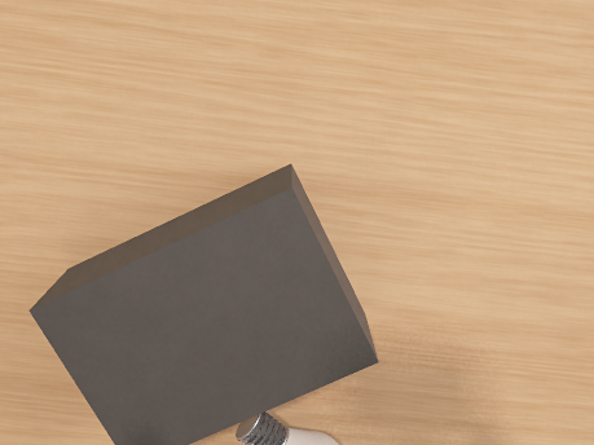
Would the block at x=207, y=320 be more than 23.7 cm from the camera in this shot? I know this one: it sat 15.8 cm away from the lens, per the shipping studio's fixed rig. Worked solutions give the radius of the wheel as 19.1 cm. no
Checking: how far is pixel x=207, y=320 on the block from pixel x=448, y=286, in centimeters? 7.5 cm
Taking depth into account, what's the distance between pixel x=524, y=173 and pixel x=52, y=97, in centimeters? I get 13.6 cm.
